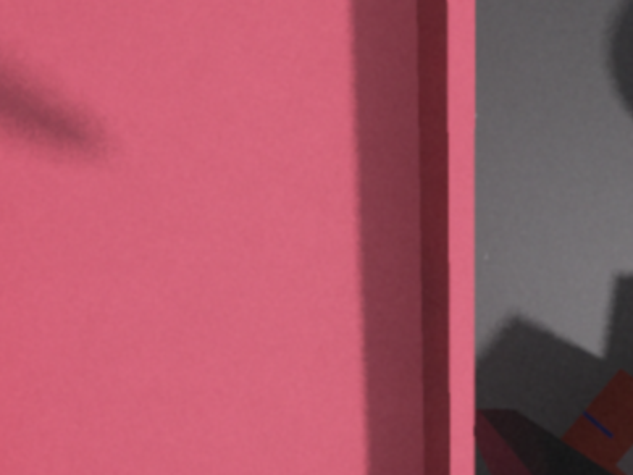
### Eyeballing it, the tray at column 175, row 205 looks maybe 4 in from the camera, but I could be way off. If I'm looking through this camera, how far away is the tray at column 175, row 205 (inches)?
7.2

